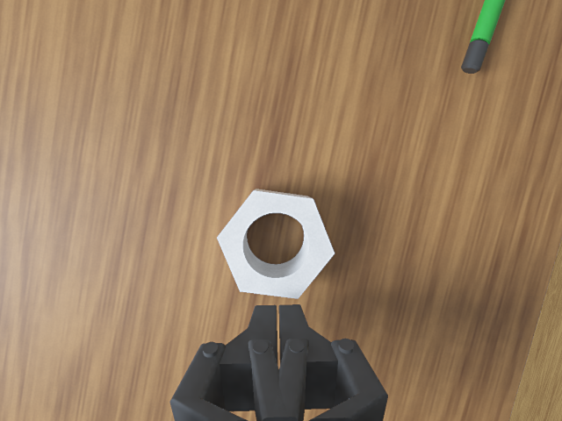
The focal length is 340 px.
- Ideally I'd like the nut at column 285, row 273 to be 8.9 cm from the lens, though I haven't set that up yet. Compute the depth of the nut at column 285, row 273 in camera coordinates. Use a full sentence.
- The z-distance from the camera to the nut at column 285, row 273 is 13.1 cm.
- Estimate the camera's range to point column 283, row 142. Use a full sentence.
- The distance from the camera to point column 283, row 142 is 14.2 cm.
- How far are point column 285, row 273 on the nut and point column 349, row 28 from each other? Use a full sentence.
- The vector from point column 285, row 273 on the nut to point column 349, row 28 has a length of 10.3 cm.
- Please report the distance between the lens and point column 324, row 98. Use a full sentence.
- The distance between the lens and point column 324, row 98 is 14.1 cm.
